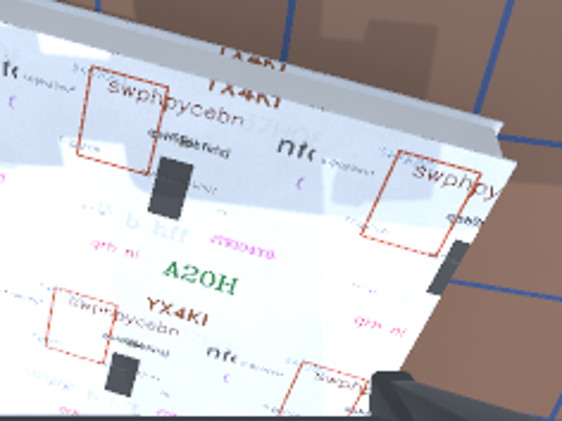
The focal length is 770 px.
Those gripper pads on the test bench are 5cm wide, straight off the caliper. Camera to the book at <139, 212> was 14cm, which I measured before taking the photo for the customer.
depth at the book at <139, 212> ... 14cm
